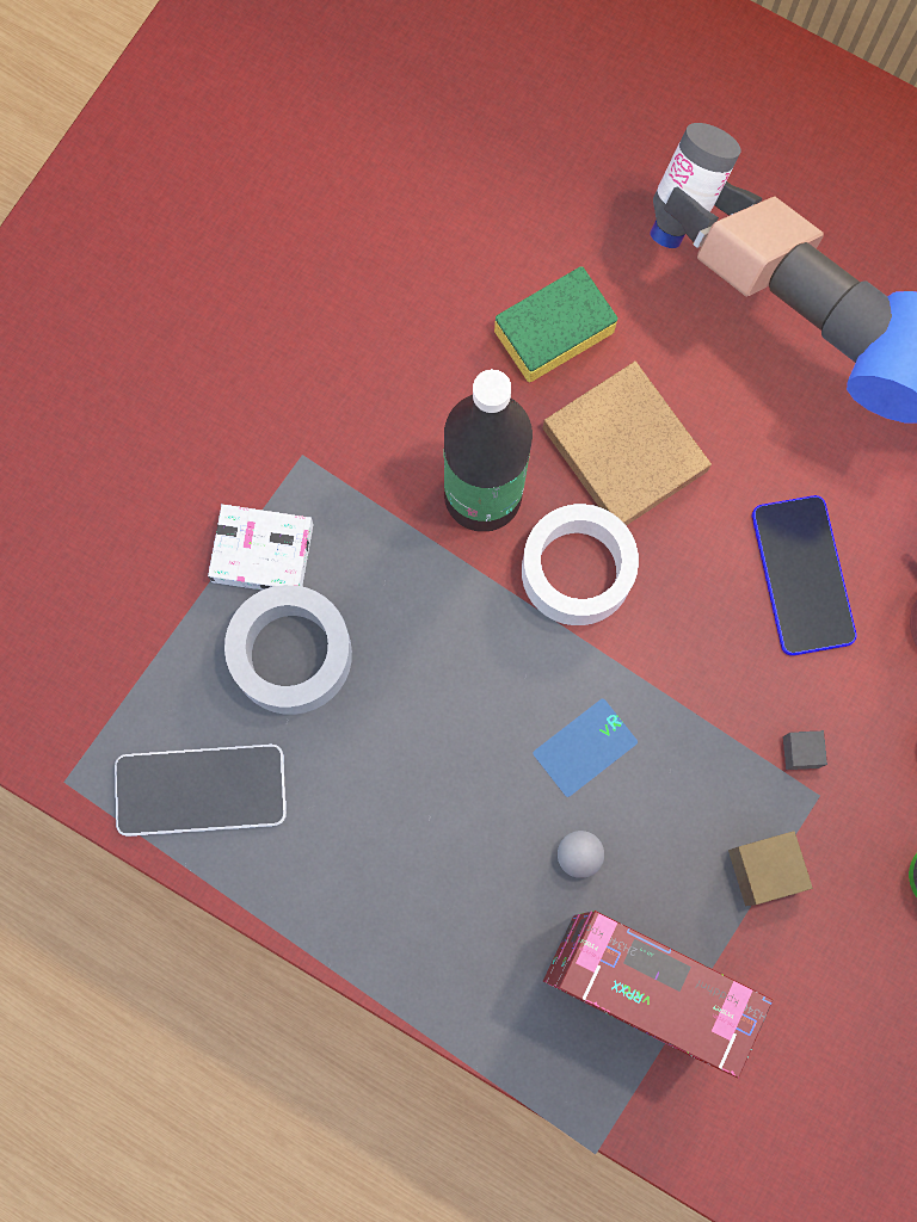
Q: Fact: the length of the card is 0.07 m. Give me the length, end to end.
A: 0.07 m
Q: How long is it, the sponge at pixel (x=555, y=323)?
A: 0.09 m
